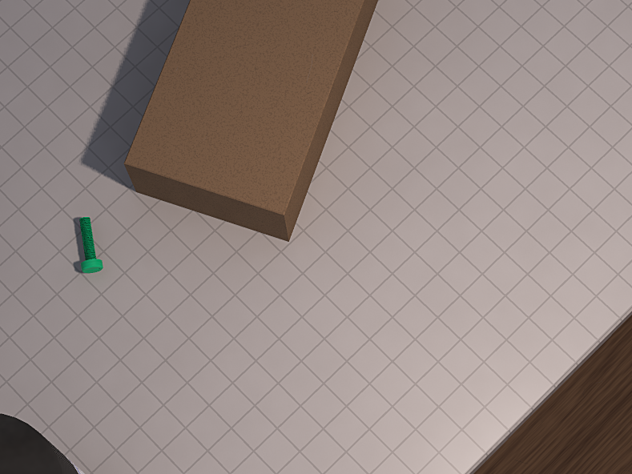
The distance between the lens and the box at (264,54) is 114cm.
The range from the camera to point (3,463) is 85cm.
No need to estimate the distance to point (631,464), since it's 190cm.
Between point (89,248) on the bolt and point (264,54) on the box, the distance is 19cm.
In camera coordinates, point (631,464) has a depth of 190cm.
